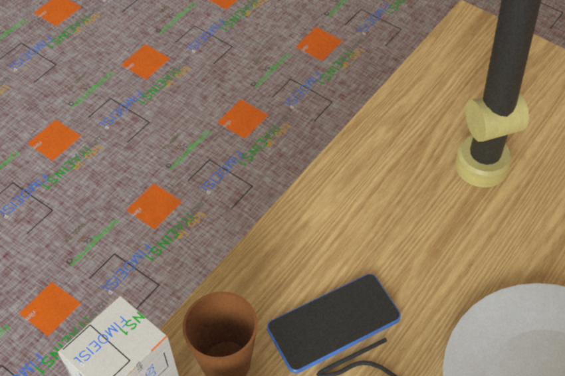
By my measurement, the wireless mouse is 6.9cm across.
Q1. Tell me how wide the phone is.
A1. roughly 7.3cm

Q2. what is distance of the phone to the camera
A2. roughly 103cm

